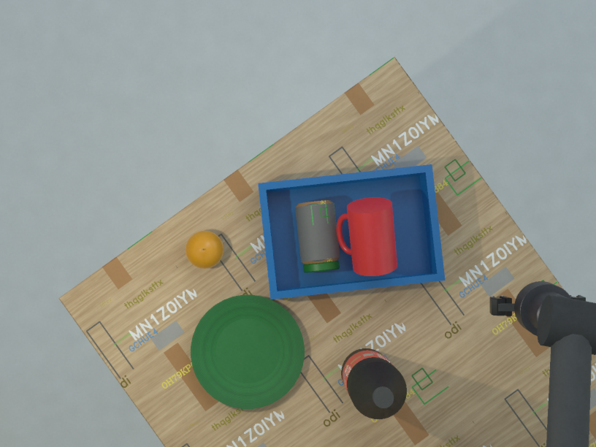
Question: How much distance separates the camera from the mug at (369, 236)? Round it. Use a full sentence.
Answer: The distance between the lens and the mug at (369, 236) is 1.7 m.

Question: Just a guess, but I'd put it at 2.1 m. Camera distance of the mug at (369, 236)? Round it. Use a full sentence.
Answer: The camera sees the mug at (369, 236) at a depth of 1.7 m.

